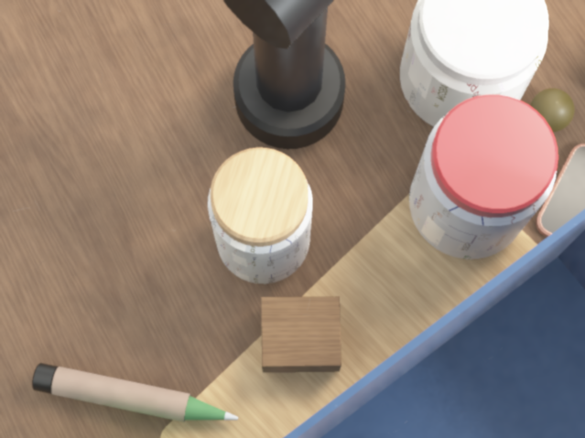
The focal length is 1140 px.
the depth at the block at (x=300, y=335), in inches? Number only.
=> 28.6
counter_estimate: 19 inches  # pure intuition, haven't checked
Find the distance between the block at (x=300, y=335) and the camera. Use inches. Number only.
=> 28.6
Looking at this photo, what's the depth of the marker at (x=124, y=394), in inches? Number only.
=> 28.7
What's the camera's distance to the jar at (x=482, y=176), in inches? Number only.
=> 26.3
